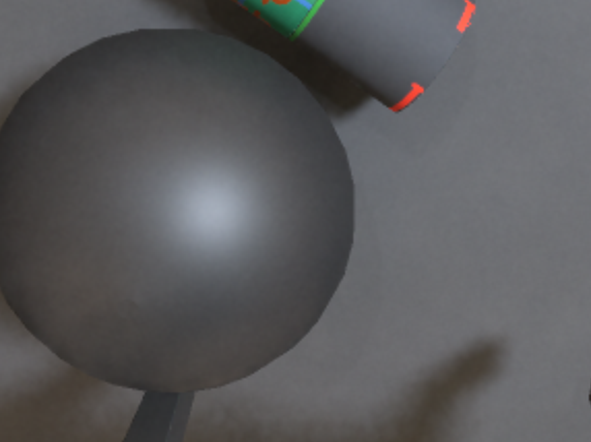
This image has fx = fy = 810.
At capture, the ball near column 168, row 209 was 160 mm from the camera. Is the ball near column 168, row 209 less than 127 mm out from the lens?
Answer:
nope
